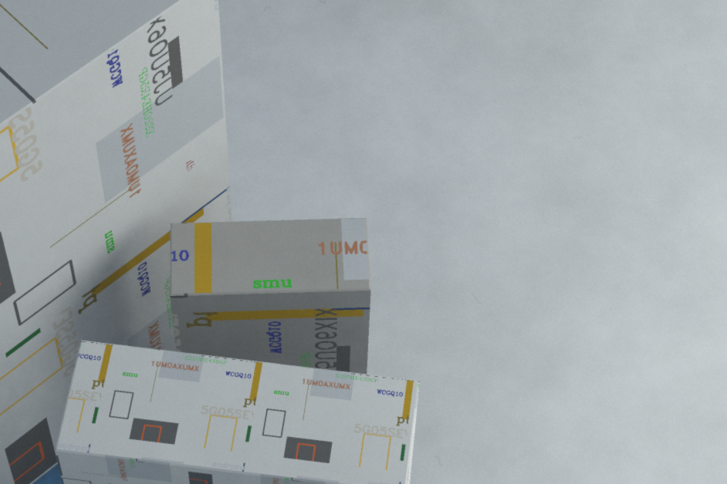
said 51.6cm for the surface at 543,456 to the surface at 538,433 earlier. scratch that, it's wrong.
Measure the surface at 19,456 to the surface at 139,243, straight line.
About 14.5cm apart.
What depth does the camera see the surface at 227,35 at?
The surface at 227,35 sits about 125.3cm away.
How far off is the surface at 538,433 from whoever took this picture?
Estimated at 110.4cm.
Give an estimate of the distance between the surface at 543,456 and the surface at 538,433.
My estimate is 1.5cm.
